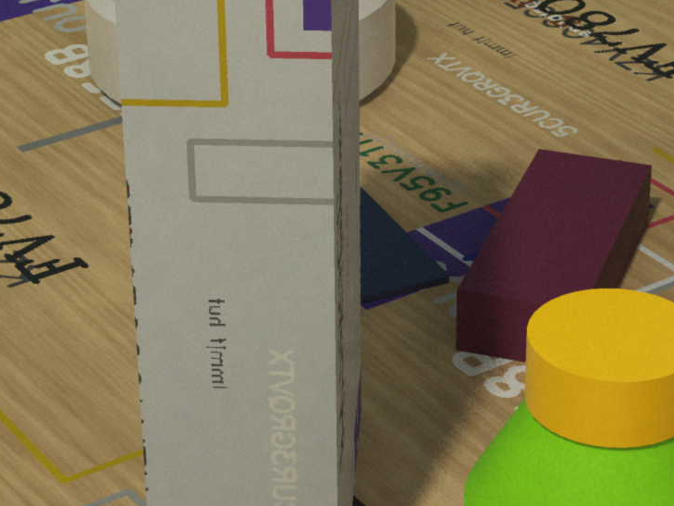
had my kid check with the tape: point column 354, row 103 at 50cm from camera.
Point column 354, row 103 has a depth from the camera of 50cm.
